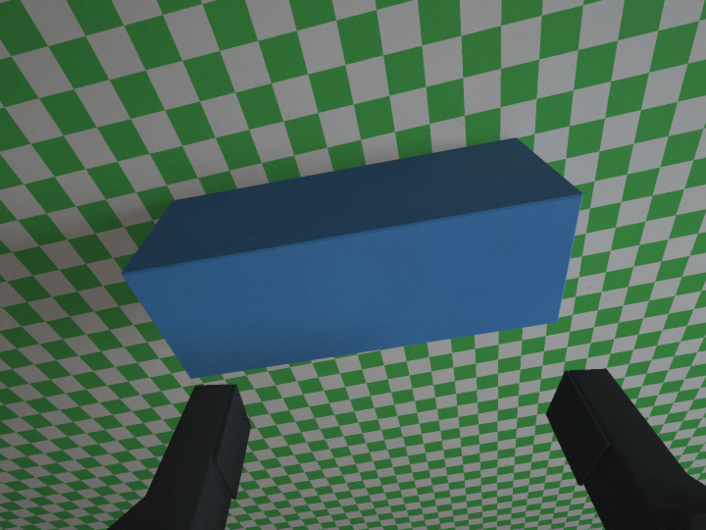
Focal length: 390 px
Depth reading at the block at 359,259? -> Its depth is about 10.8 centimetres.
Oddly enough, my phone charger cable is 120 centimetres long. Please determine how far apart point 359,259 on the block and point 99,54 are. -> The distance is about 9.8 centimetres.
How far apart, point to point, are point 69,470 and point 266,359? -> About 21.8 centimetres.
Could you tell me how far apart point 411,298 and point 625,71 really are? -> It's about 10.1 centimetres.
